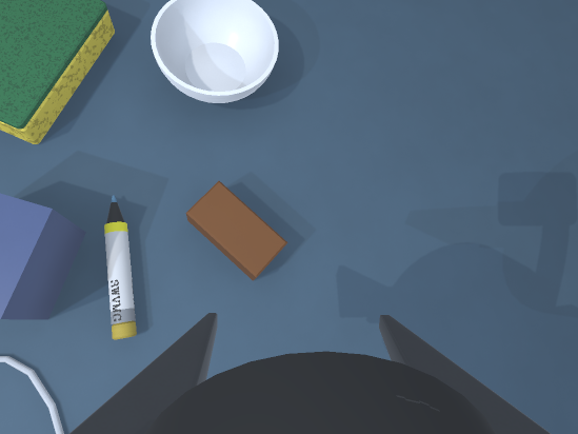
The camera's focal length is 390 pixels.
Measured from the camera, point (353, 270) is 29 centimetres away.
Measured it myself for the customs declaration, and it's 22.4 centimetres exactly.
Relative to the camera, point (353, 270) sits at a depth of 22.4 centimetres.
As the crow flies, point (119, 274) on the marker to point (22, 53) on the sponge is 12.5 centimetres.
